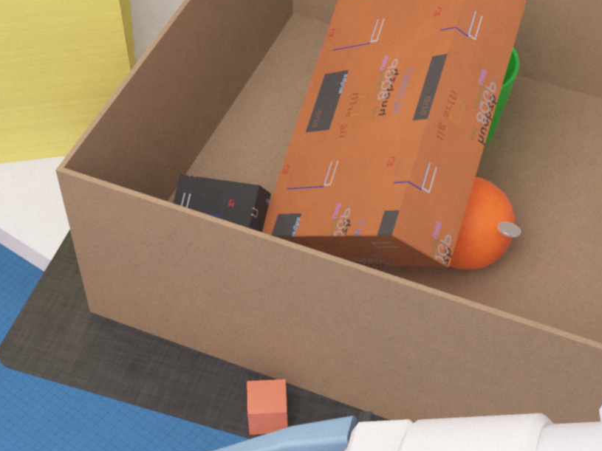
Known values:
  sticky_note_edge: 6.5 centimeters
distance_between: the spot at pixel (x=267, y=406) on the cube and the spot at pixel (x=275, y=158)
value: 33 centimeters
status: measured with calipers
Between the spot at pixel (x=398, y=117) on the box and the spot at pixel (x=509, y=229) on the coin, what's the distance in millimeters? 157 mm.
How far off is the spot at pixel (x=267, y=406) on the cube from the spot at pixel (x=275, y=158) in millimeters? 330 mm.
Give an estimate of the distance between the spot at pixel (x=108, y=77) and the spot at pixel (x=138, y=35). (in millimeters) 215 mm.
